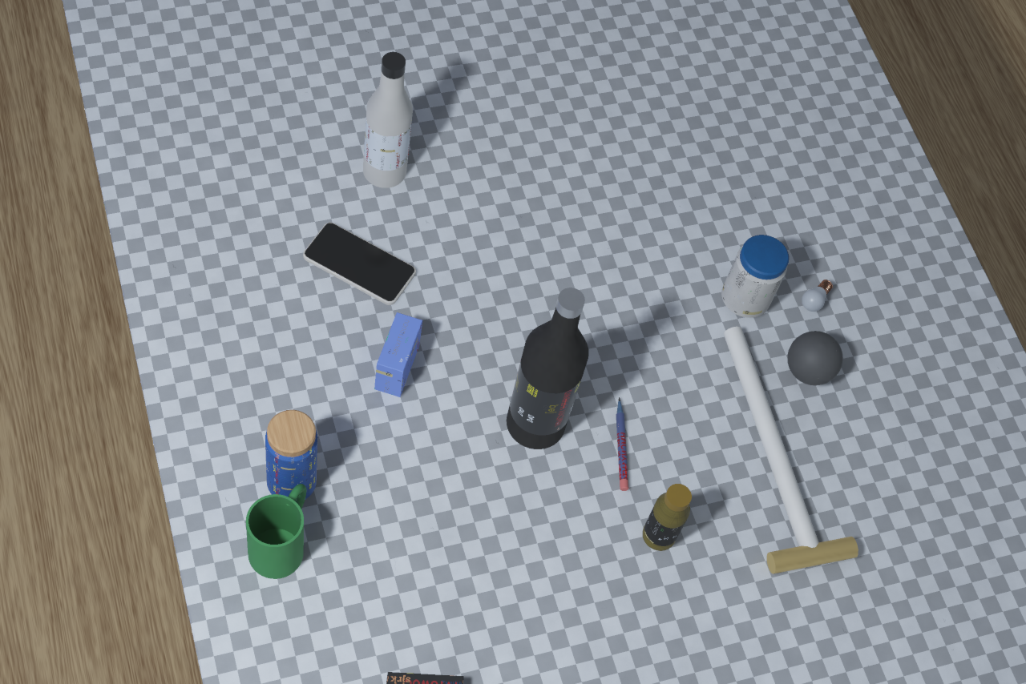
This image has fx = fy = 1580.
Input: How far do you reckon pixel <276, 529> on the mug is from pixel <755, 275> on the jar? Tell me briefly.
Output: Estimated: 2.3 ft.
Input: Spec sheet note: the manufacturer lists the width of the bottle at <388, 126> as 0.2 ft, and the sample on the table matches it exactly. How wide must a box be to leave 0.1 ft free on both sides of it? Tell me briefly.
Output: That would be 0.4 ft.
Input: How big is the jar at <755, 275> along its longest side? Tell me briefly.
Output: 0.4 ft end to end.
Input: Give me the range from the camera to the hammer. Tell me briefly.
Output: 6.9 ft.
